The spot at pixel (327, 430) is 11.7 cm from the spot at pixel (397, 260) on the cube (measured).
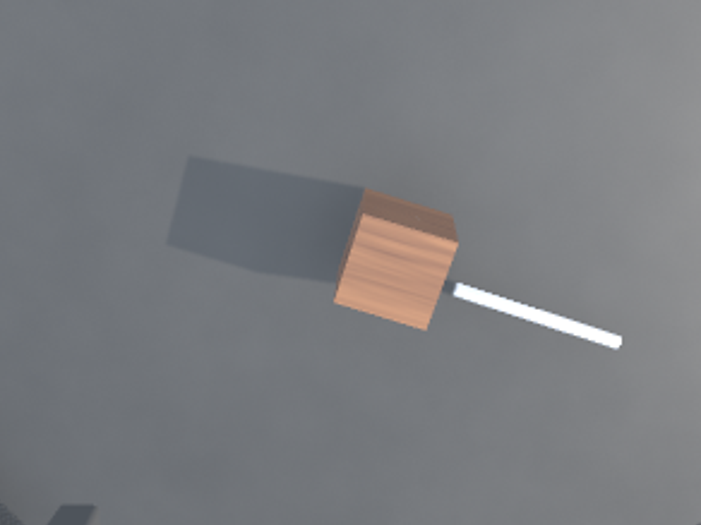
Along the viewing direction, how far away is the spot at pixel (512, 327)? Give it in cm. 45.7
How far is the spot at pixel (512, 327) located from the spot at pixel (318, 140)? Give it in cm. 12.7
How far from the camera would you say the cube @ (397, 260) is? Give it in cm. 40.4
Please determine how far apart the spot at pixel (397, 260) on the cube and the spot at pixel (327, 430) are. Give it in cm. 11.7
